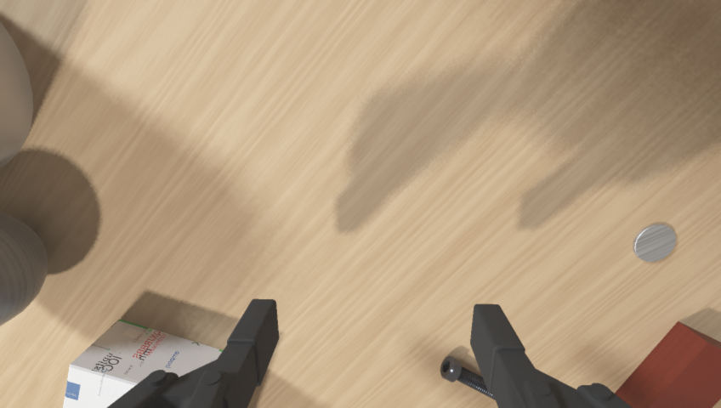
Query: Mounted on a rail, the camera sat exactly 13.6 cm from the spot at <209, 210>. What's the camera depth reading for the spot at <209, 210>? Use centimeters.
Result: That's 13.6 cm.
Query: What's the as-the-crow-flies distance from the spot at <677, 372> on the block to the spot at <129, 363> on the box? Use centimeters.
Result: I get 21.1 cm.
